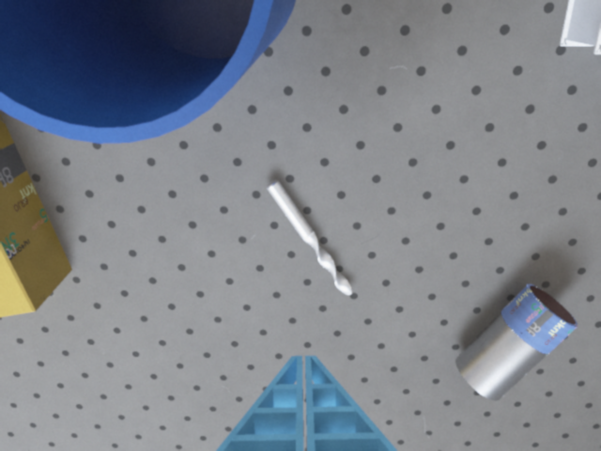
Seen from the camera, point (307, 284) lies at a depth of 0.234 metres.
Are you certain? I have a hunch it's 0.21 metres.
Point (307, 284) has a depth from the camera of 0.234 metres.
